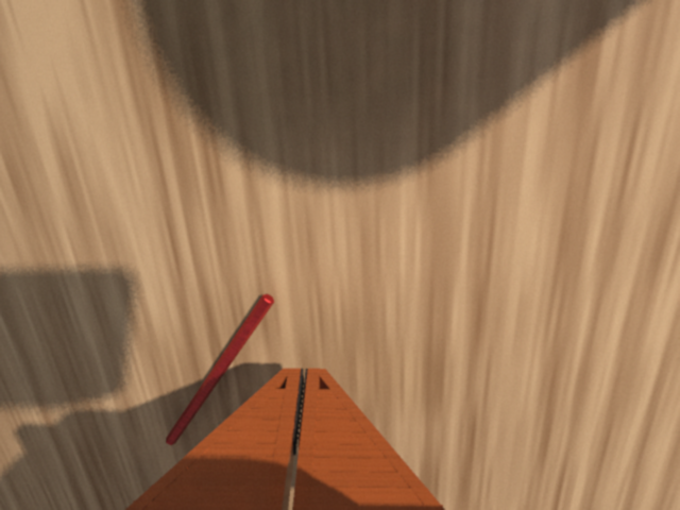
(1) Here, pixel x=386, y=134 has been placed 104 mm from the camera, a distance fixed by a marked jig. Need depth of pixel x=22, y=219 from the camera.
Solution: 126 mm
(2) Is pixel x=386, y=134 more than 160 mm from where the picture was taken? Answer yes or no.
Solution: no
